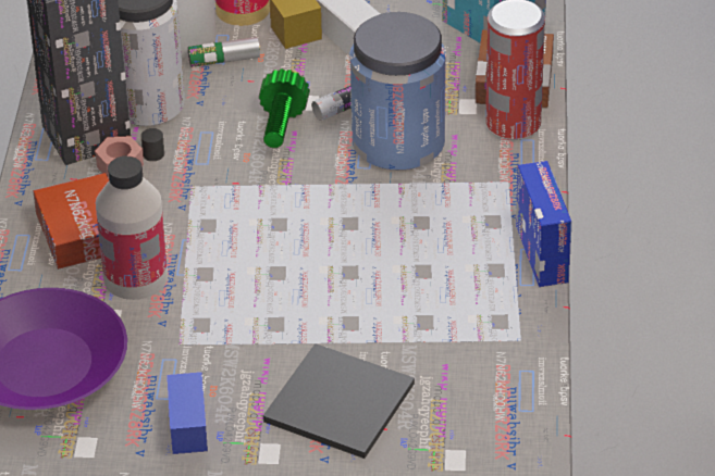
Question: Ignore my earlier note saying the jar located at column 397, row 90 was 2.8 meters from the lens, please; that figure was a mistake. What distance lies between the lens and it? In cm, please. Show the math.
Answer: Real size ≈ 14.8 cm
Edge pixels: (398, 12), (398, 170)
Size in the image = 170 - 12 = 158 px
Focal length ≈ 2470 px
Distance from the camera = focal length · real size / size in the image = 2470 · 14.8 / 158 = 231.4 cm
